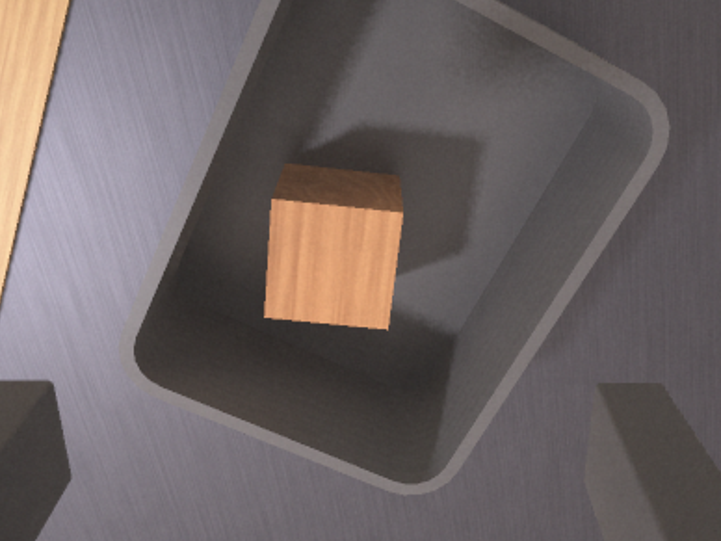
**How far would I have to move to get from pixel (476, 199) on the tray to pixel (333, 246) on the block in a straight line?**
0.05 m

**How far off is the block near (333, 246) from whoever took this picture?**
0.198 m

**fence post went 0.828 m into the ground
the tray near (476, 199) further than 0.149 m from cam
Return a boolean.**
True

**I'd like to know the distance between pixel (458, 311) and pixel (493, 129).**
0.055 m

